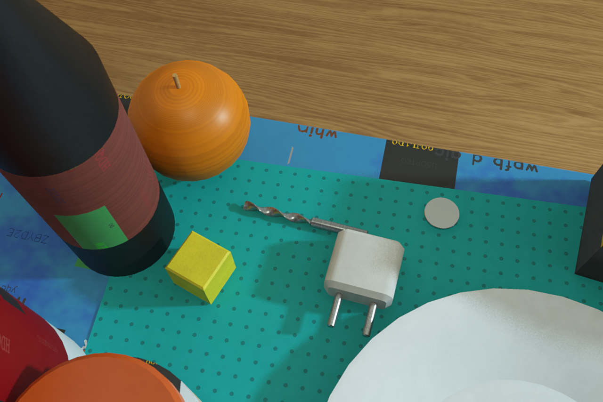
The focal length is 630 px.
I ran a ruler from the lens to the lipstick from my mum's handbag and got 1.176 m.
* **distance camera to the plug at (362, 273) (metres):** 0.332
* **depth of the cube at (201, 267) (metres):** 0.33
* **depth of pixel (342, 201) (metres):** 0.374
